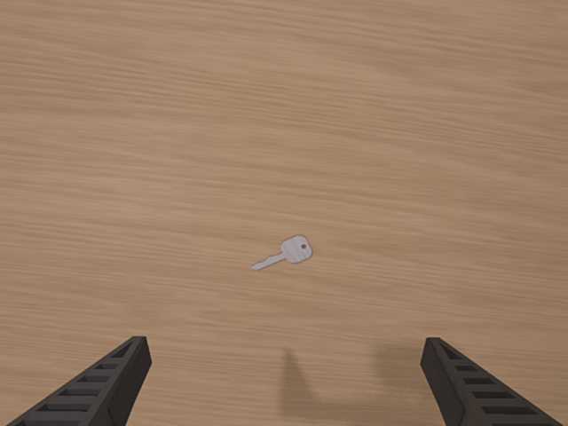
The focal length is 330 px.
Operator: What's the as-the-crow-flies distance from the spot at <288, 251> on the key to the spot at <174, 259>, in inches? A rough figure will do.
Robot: 3 in
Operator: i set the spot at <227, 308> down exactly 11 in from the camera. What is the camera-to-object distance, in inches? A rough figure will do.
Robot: 11 in
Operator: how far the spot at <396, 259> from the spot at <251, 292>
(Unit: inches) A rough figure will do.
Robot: 5 in
